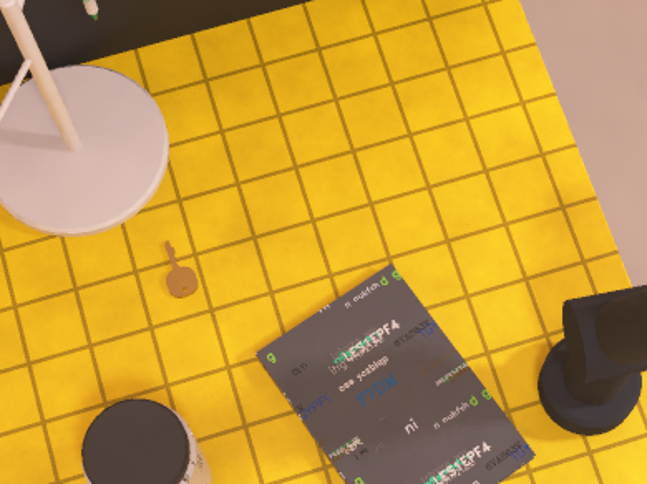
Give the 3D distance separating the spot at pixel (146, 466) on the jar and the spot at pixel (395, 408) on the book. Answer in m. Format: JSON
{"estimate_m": 0.224}
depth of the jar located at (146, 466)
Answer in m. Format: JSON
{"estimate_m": 0.961}
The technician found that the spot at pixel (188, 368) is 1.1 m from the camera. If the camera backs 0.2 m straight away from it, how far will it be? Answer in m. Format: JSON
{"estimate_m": 1.3}
